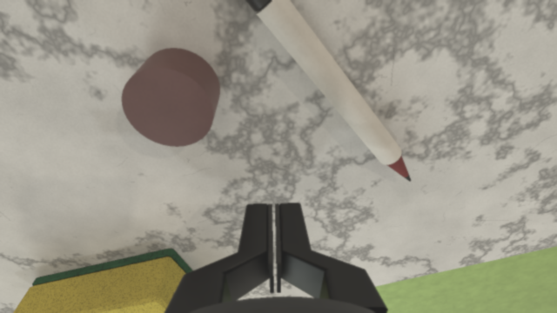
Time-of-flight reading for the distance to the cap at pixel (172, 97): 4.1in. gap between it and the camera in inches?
4.1in
